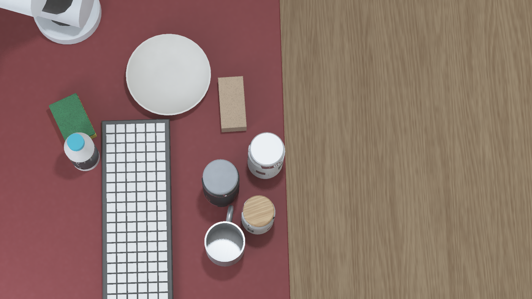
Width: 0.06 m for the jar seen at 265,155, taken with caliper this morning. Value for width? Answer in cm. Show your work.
Physical span ≈ 6.0 cm (given)
So the width is 6.0 cm.
